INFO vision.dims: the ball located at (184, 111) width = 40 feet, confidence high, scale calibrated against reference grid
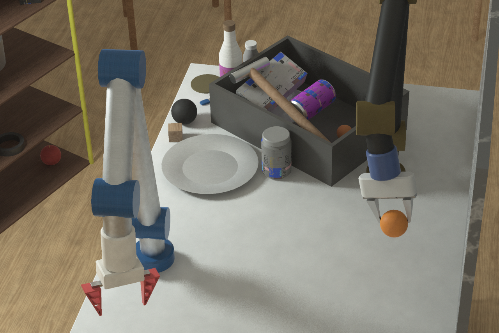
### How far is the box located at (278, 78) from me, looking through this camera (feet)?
9.8 feet

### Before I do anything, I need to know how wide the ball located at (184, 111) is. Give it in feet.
40 feet can't be right. It looks like about 0.2 feet.

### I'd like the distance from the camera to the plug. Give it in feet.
10.2 feet

